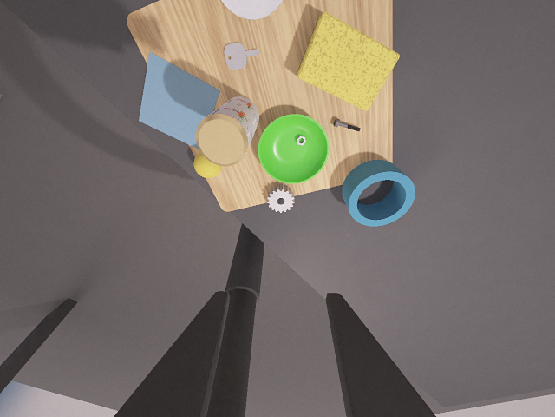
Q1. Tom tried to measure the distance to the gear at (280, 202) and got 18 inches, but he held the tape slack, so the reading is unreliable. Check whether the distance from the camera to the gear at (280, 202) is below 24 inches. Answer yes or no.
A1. yes

